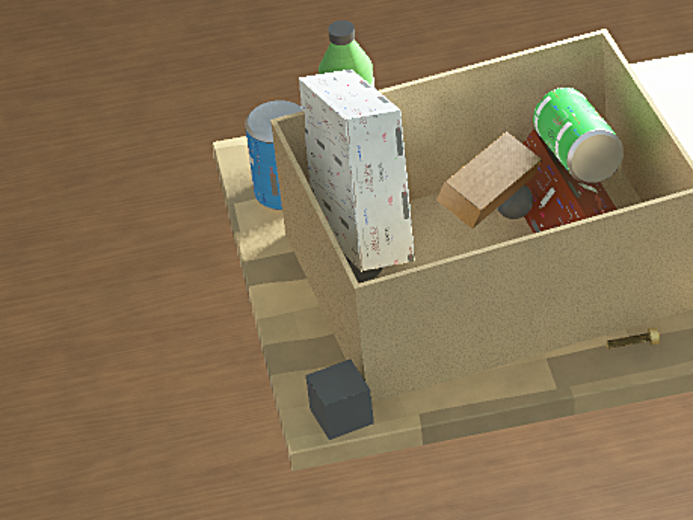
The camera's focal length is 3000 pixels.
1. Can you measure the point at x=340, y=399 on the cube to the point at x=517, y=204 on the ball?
approx. 0.33 metres
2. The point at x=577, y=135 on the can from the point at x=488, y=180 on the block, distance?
approx. 0.11 metres
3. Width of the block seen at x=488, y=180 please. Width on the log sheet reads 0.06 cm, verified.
That 0.06 cm doesn't fit this picture. I'd estimate 0.06 metres.
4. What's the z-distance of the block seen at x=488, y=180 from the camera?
approx. 3.29 metres
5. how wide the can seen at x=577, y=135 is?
approx. 0.06 metres
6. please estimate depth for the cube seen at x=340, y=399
approx. 3.16 metres
